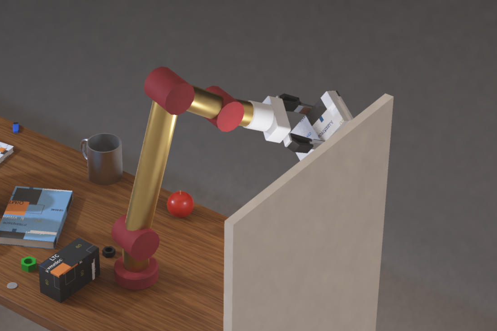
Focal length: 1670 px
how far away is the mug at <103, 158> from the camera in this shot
12.9 feet
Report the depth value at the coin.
12 feet
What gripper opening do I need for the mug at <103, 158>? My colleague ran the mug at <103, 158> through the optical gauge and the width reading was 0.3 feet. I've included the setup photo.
0.3 feet
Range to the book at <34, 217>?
13.4 feet
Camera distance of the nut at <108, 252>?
13.1 feet
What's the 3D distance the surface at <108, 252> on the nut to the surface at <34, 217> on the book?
0.7 feet
